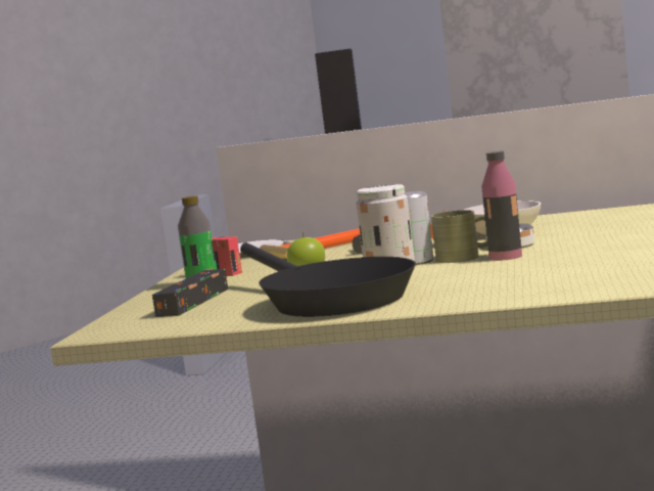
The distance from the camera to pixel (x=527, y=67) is 9.4 feet.
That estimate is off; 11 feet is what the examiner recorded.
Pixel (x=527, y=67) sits 11 feet from the camera.
